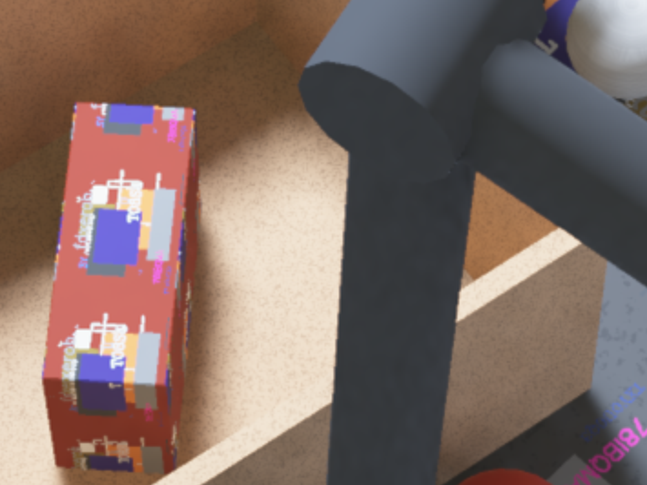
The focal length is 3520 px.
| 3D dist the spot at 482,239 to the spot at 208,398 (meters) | 0.16 |
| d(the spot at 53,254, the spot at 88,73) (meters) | 0.1 |
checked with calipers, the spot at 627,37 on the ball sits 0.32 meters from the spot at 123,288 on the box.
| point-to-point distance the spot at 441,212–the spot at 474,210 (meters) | 0.6 |
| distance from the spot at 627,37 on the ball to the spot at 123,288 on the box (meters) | 0.32 |
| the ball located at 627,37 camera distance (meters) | 1.89 |
